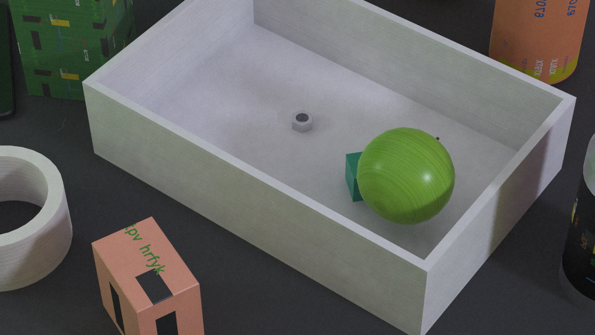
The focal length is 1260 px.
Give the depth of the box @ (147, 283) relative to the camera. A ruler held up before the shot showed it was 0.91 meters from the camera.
0.91 meters

